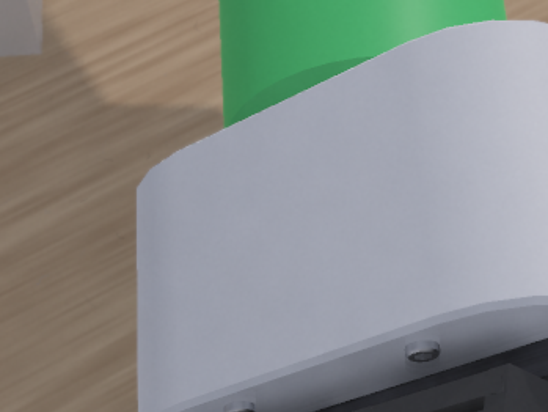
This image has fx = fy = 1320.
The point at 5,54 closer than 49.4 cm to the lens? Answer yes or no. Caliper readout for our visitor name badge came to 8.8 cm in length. Yes
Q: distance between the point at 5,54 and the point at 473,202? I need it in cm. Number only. 25.2
